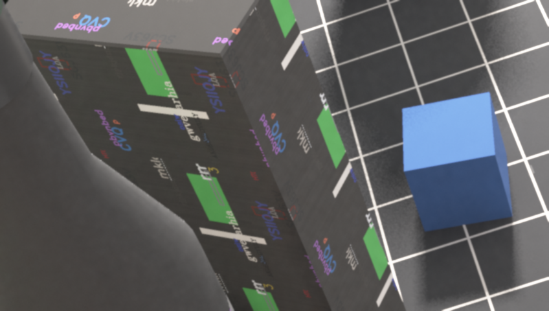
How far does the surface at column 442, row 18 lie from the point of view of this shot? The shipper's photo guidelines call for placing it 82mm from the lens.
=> about 644mm
